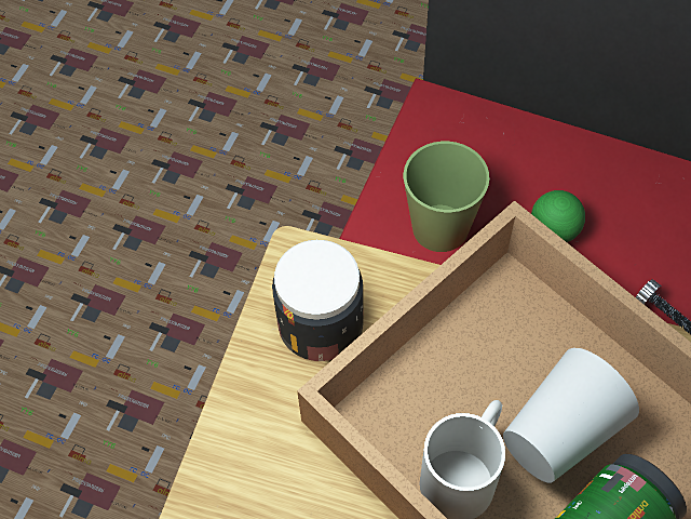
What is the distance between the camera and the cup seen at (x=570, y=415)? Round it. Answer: 97 cm.
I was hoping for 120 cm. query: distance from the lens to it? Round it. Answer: 97 cm.
